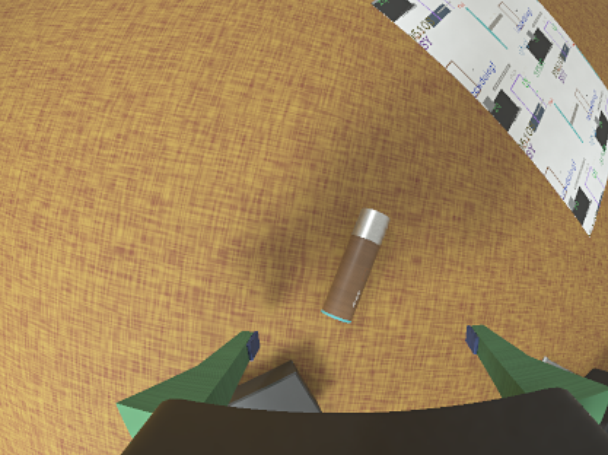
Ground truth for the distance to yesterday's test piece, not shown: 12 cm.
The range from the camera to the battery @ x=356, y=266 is 18 cm.
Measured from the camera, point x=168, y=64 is 18 cm away.
